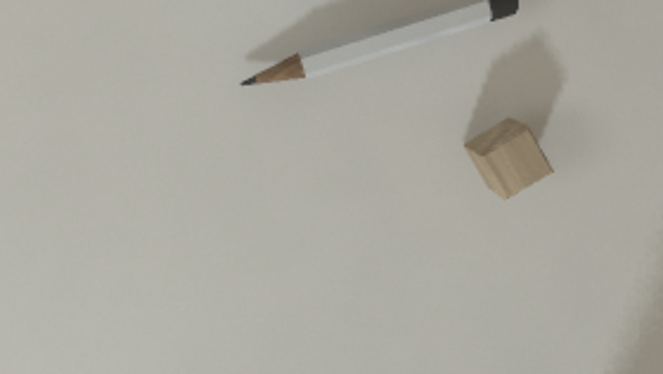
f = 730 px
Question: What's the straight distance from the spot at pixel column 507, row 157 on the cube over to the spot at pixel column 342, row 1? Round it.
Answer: 0.08 meters or so.

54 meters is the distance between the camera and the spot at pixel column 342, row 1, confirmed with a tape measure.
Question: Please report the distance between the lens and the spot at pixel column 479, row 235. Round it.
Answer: Roughly 0.29 meters.

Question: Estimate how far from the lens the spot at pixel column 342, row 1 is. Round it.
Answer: Roughly 0.26 meters. The 54 meters figure must have the wrong number or unit.

